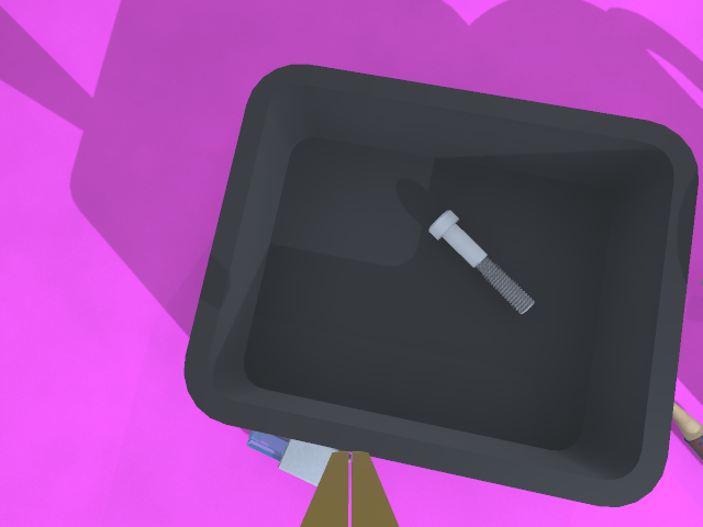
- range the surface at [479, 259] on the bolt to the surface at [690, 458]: 114 millimeters
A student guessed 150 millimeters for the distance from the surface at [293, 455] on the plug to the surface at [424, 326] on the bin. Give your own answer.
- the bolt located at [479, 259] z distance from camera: 217 millimeters
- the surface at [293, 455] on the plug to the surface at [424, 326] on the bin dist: 73 millimeters
